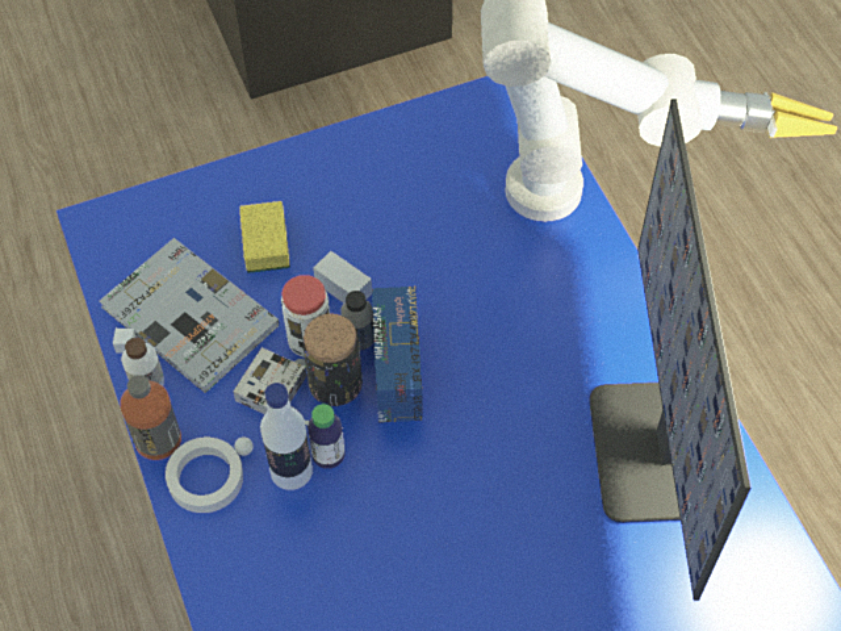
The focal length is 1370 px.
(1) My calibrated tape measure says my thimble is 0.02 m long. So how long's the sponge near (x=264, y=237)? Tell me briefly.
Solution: The overall length of the sponge near (x=264, y=237) works out to 0.11 m.
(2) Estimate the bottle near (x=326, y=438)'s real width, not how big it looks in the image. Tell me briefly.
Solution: The width across the bottle near (x=326, y=438) works out to 0.05 m.
